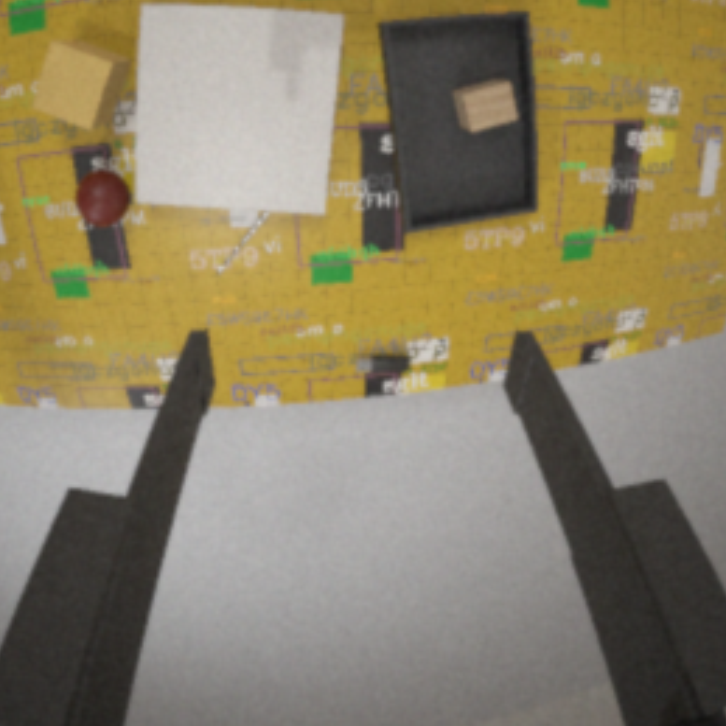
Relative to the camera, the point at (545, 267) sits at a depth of 0.41 metres.
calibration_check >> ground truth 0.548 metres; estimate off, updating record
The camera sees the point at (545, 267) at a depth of 0.548 metres.
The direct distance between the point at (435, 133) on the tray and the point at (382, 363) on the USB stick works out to 0.252 metres.
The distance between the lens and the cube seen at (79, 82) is 0.321 metres.
